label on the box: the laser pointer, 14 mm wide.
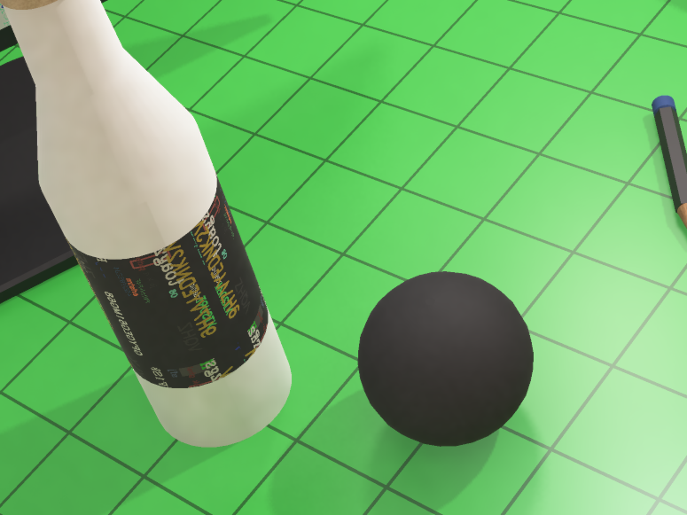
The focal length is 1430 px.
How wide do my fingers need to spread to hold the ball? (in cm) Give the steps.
Depth ≈ 53.1 cm
Edge pixels: (383, 296), (507, 420)
Size in the image = √((507 − 383)² + (420 − 296)²) = 175 px
Actual size = depth × size in the image / focal length = 53.1 × 175 / 1430 = 6.5 cm
